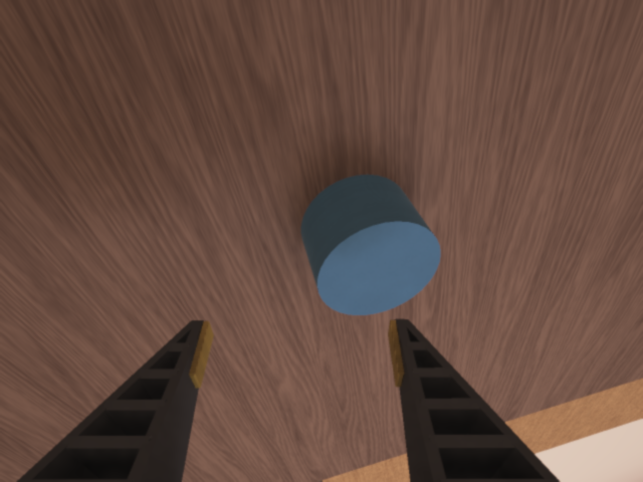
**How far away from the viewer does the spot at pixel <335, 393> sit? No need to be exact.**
30 cm.

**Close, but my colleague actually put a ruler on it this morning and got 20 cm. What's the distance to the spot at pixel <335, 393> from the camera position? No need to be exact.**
20 cm.

